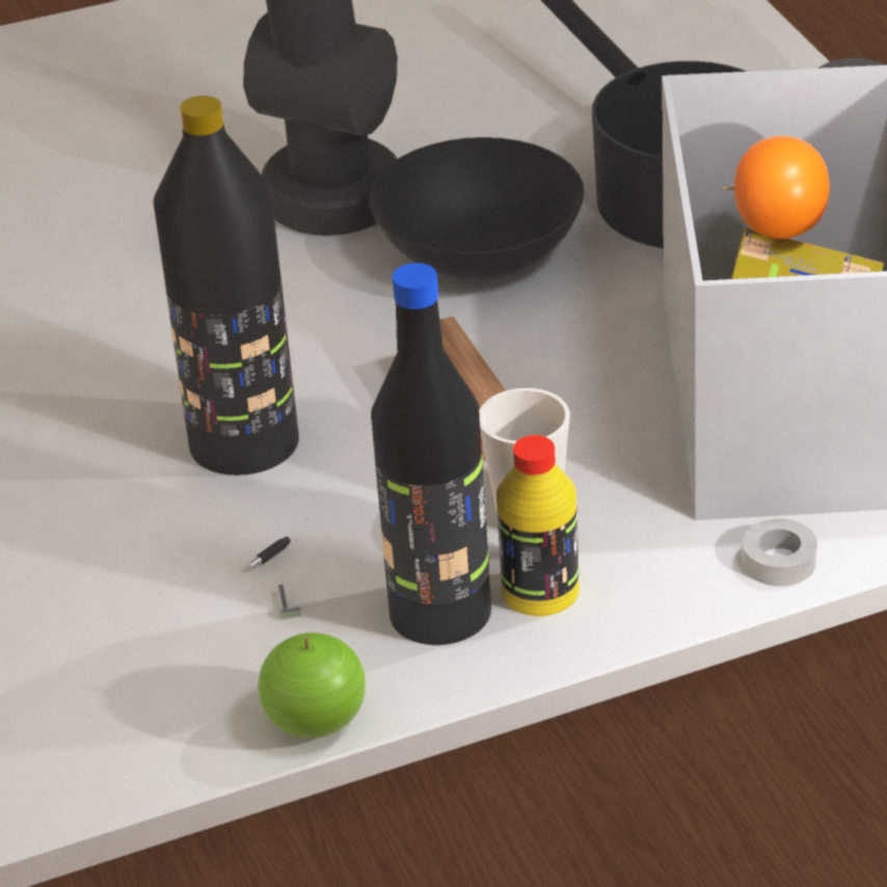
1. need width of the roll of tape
0.06 metres or so.
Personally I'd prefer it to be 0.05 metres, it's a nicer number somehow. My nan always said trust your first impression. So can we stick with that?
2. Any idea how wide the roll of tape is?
0.06 metres, roughly.
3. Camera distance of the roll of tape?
Somewhere near 2.01 metres.
